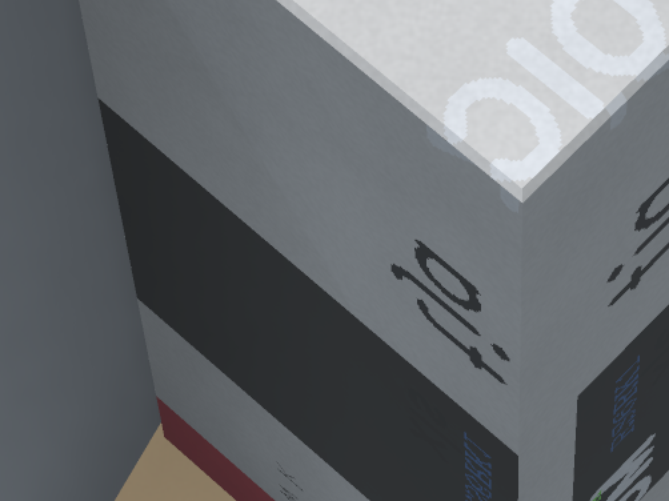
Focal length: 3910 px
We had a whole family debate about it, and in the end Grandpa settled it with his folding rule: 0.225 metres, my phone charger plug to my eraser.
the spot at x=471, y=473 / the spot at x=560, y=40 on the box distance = 0.082 metres
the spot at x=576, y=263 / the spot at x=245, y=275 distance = 0.067 metres
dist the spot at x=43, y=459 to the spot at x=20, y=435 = 0.014 metres
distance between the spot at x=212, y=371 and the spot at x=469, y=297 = 0.099 metres
